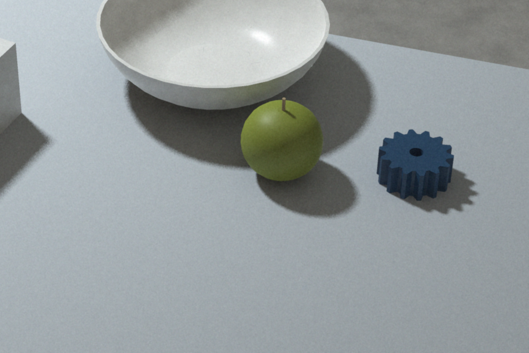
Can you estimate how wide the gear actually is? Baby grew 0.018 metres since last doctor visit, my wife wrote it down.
~0.054 metres

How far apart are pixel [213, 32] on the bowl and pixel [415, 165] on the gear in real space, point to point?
~0.244 metres

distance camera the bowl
~1.267 metres

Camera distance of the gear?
~1.107 metres

